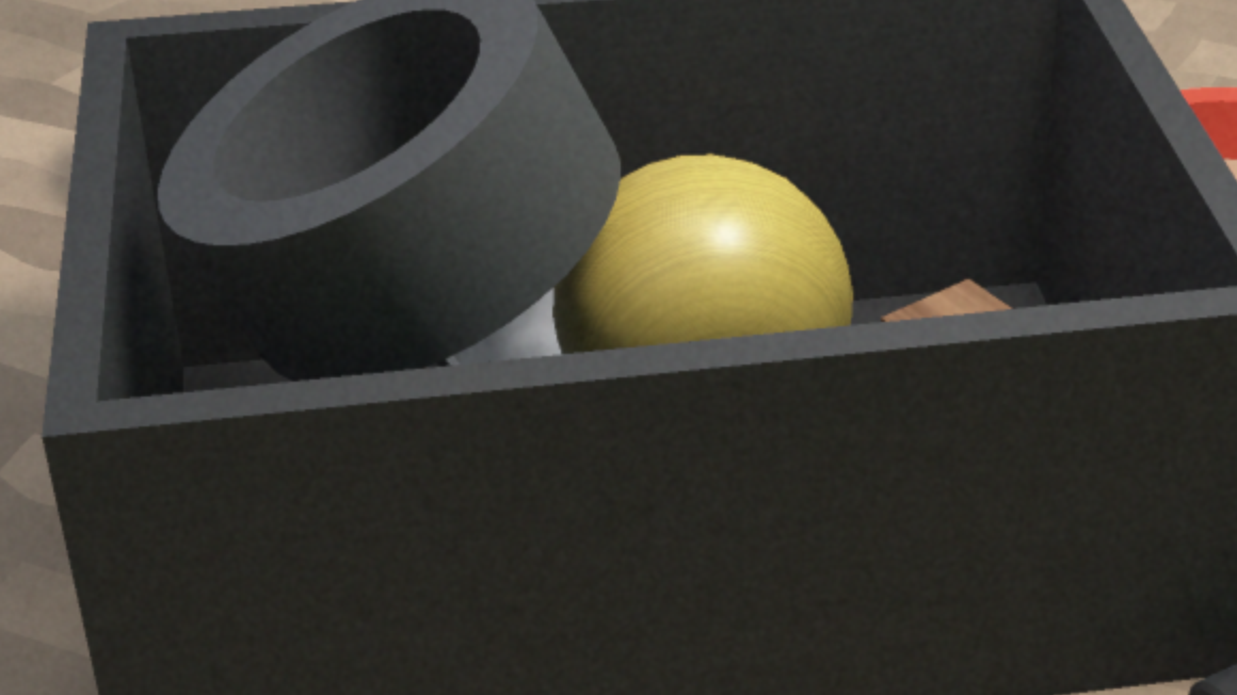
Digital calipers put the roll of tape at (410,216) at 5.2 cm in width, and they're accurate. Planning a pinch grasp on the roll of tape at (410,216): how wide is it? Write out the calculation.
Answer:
Physical span: about 5.2 cm (from the question)
There's nothing to calculate: the width is 5.2 cm.
